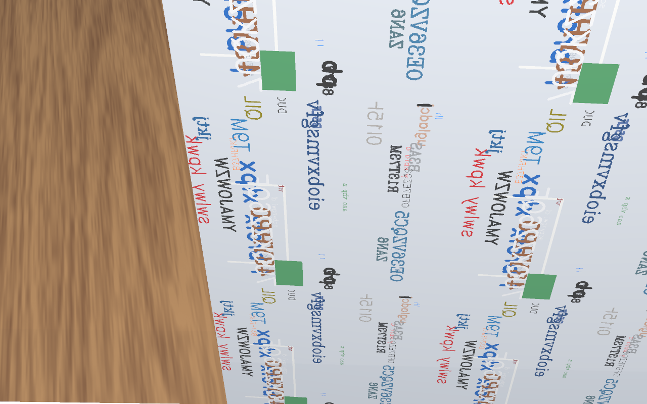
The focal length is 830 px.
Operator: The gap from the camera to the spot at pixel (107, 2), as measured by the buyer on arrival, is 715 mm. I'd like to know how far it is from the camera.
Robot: 715 mm.
